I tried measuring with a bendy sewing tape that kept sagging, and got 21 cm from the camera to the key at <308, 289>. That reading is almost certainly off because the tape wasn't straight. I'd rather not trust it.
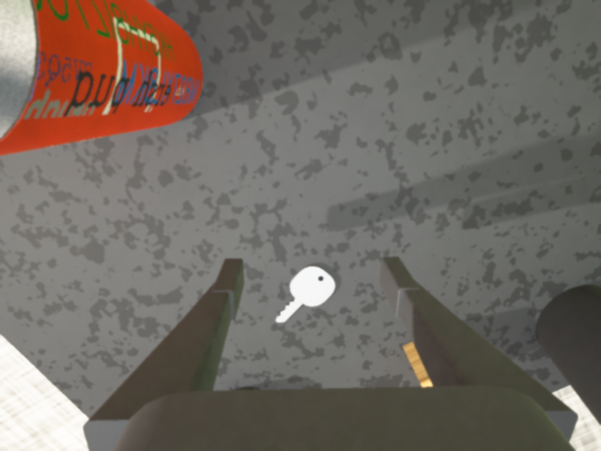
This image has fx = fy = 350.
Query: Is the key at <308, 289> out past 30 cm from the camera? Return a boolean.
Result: false
